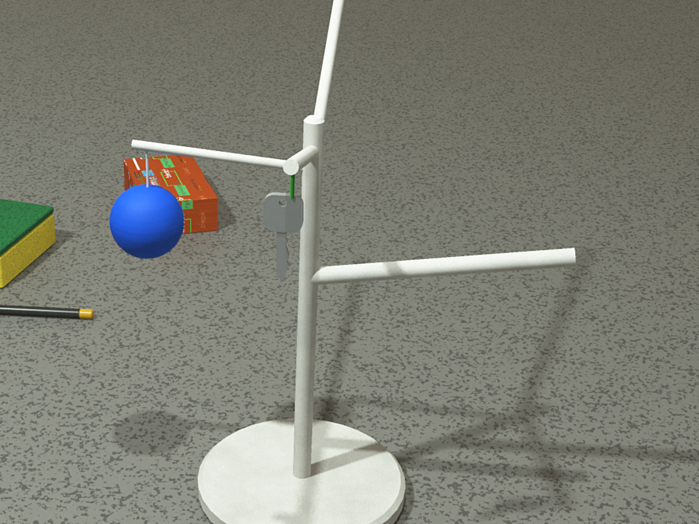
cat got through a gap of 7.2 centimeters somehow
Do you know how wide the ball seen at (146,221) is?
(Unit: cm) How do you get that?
Distance from the camera ≈ 65.5 cm
Edge pixels: (109, 221), (184, 221)
Apparent size = 184 − 109 = 75 px
Focal length ≈ 1160 px
True size = distance from the camera × apparent size / focal length = 65.5 × 75 / 1160 = 4.2 cm
